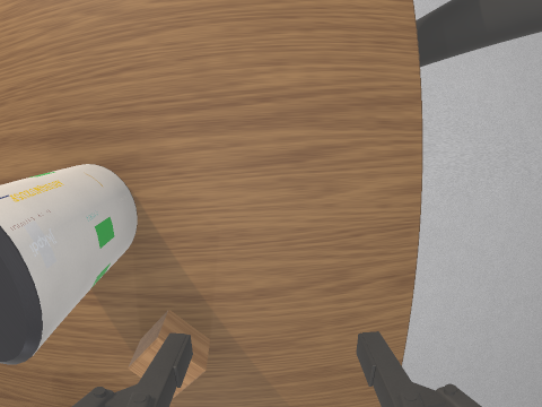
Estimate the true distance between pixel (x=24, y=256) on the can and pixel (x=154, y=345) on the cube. Roughly 11.9 centimeters in a straight line.
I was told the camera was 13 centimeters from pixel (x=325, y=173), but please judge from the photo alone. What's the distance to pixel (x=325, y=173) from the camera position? Around 20.5 centimeters.
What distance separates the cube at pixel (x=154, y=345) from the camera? I'd estimate 18.1 centimeters.
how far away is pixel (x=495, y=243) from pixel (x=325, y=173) Around 102.3 centimeters, point to point.
